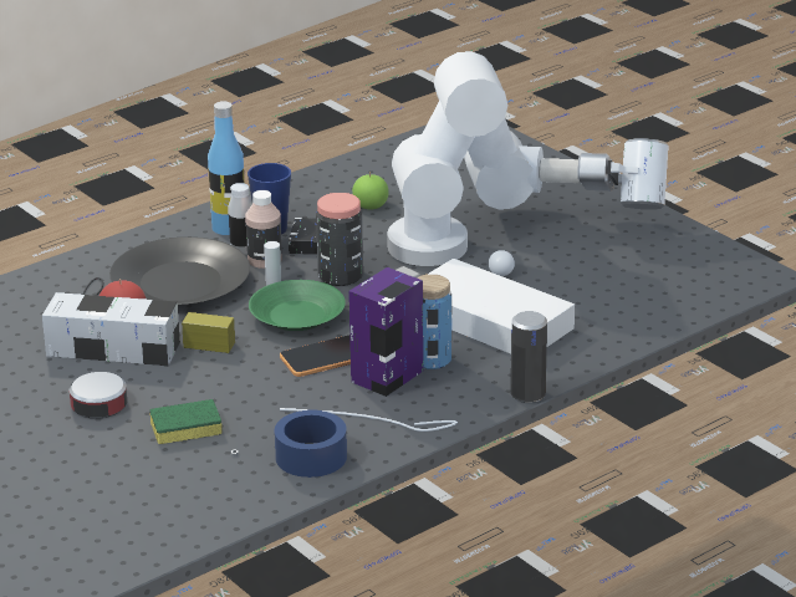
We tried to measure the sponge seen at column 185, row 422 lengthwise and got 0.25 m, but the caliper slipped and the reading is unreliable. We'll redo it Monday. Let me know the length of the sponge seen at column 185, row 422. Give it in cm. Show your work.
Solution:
Distance from the camera ≈ 330.3 cm
Edge pixels: (152, 426), (219, 416)
Size in the image = √((219 − 152)² + (426 − 416)²) = 68 px
Focal length ≈ 2250 px
Actual size = distance from the camera × size in the image / focal length = 330.3 × 68 / 2250 = 10.0 cm
